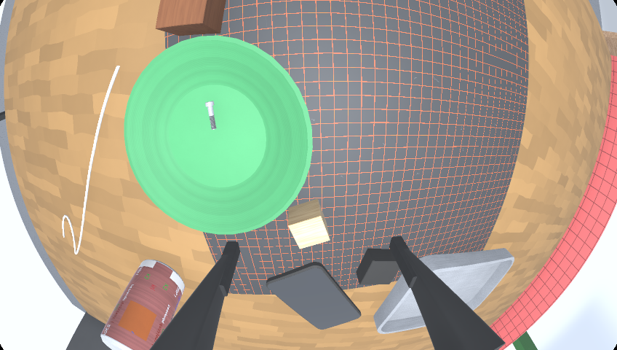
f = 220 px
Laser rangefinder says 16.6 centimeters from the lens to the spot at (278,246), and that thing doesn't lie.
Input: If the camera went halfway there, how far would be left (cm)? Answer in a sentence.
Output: Going by the figure you gave, it's 8.3 centimeters.
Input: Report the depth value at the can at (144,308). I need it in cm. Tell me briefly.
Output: 12.2 centimeters.
